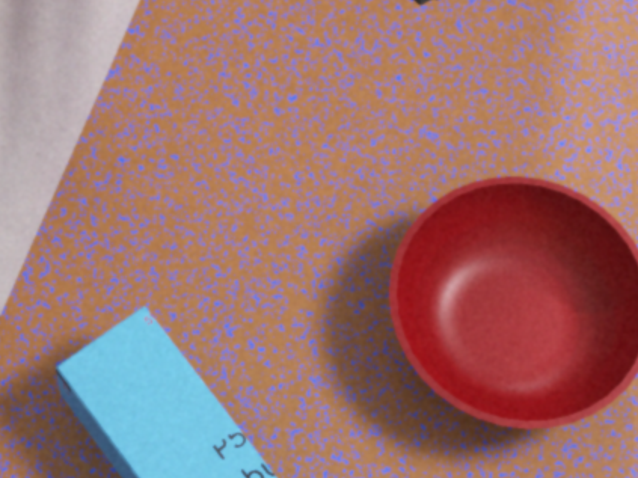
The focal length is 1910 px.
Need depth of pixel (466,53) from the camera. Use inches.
About 32.7 in.
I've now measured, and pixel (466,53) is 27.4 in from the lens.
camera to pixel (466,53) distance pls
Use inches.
27.4 in.
